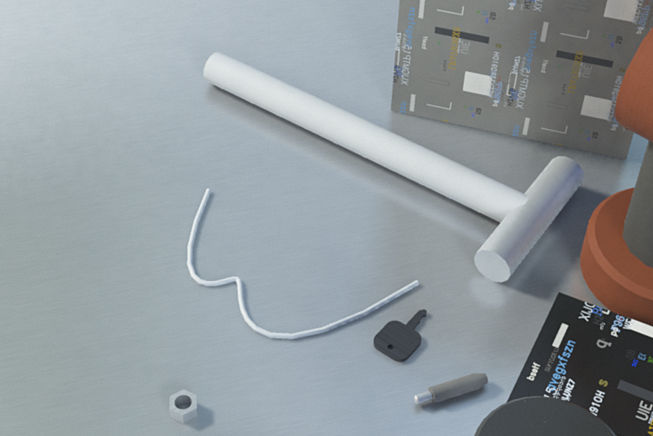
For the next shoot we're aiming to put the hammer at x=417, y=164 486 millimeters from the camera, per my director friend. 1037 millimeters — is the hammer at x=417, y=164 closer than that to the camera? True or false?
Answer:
true
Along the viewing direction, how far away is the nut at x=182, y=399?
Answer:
699 millimeters.
